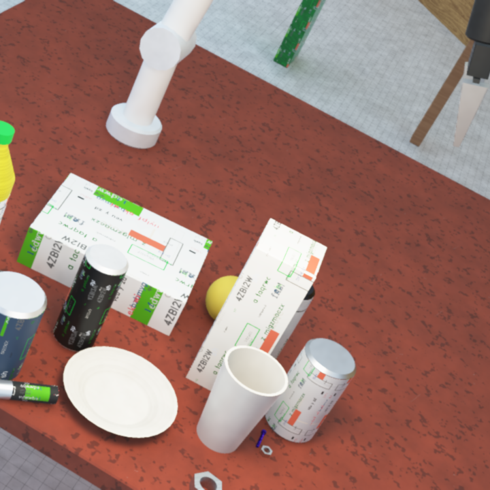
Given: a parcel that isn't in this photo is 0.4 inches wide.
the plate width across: 5.5 inches
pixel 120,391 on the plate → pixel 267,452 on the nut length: 7.4 inches
